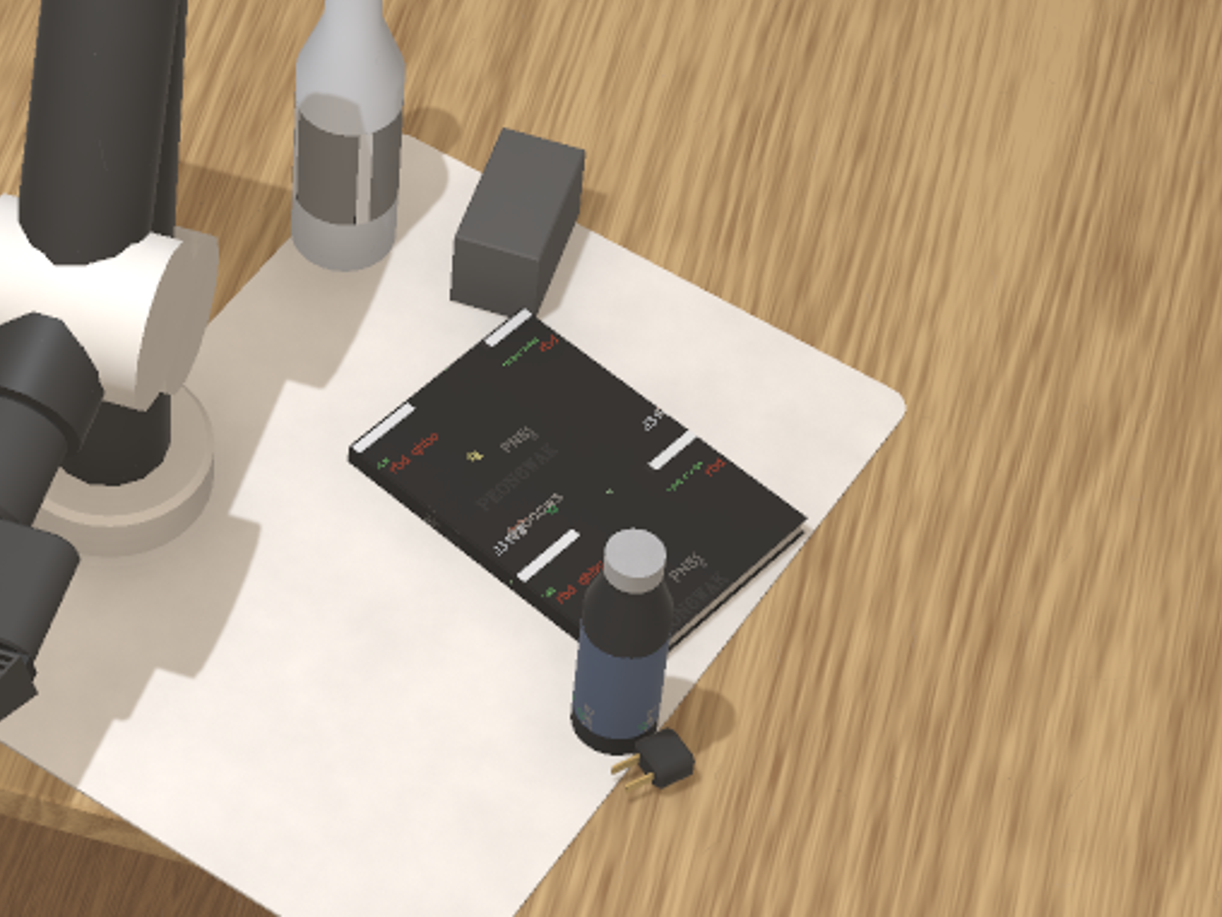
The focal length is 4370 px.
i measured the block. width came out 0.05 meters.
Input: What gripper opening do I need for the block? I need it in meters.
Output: 0.05 meters
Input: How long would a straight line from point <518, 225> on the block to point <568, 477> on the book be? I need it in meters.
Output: 0.13 meters
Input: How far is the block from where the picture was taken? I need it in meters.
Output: 2.11 meters
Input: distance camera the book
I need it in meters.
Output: 2.05 meters
